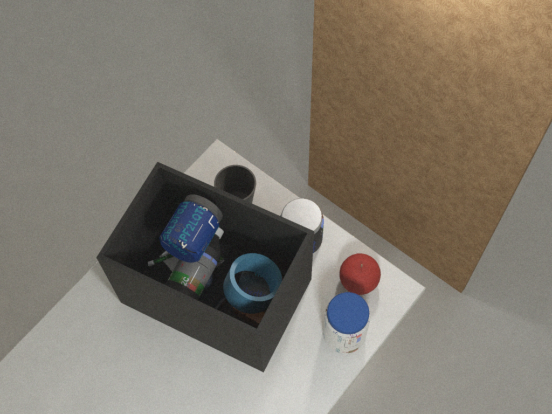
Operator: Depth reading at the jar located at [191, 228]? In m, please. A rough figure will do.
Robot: Roughly 1.4 m
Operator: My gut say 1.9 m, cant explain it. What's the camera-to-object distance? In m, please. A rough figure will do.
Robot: Roughly 1.4 m
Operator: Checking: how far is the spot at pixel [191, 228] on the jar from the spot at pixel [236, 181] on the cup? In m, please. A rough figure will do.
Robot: Roughly 0.3 m
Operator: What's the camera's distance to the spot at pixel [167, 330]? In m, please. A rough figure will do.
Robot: Roughly 1.5 m
